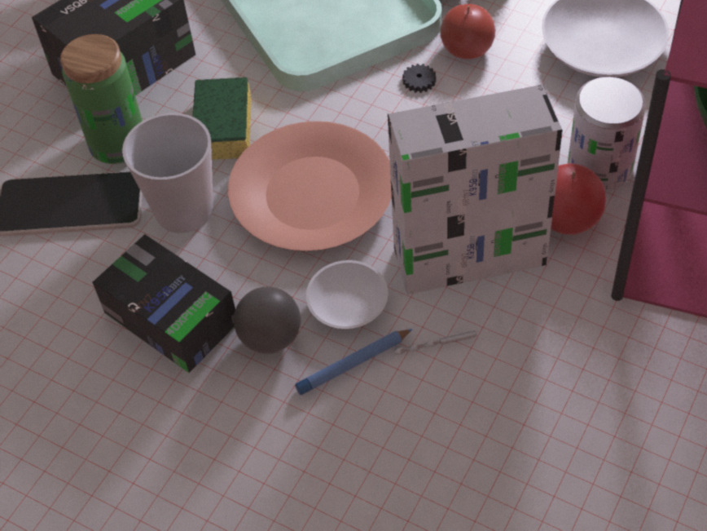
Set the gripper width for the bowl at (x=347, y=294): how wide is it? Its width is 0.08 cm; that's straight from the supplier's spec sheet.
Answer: That 0.08 cm doesn't fit this picture. I'd estimate 0.08 meters.
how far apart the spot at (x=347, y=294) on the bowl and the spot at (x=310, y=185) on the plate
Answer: 0.15 meters
